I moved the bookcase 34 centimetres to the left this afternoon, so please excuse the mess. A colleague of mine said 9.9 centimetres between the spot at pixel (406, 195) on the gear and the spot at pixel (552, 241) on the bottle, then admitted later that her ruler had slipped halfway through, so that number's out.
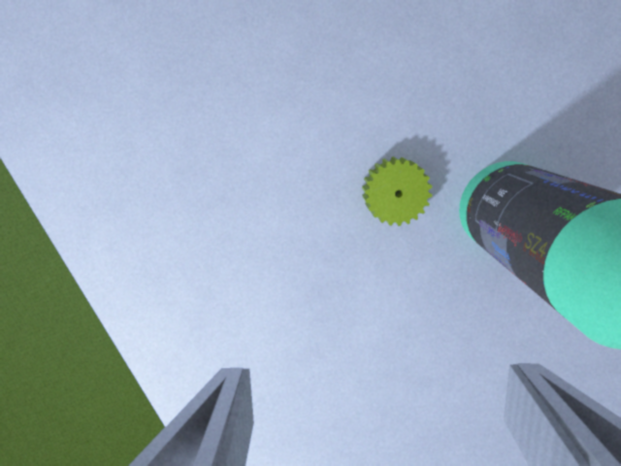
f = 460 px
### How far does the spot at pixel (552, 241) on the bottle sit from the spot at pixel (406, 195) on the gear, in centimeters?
11.4 centimetres

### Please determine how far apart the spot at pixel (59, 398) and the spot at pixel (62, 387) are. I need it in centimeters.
3.1 centimetres

